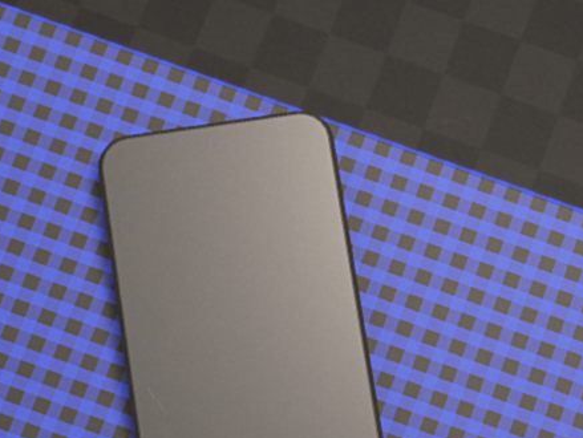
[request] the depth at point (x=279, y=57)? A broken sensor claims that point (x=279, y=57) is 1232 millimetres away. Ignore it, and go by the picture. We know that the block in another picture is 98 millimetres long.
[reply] ~1653 millimetres.
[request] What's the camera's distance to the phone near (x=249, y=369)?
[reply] ~648 millimetres.
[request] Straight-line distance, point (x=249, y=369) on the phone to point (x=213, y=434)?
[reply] ~23 millimetres.
